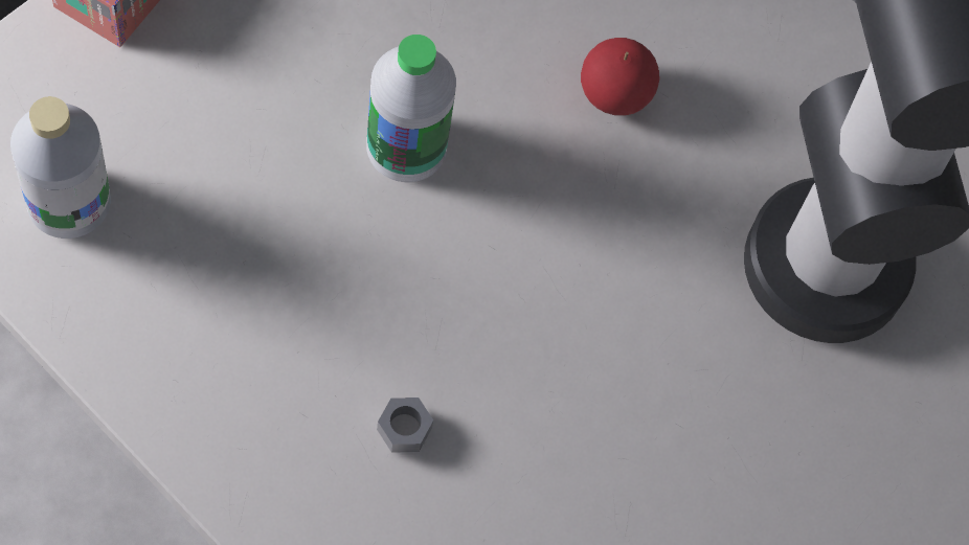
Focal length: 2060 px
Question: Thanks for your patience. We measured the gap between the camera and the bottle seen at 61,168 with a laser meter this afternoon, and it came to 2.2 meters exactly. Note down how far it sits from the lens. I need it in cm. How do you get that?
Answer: Distance from the camera ≈ 220.0 cm (from the question)
No estimate is needed, so the answer is 220.0 cm.
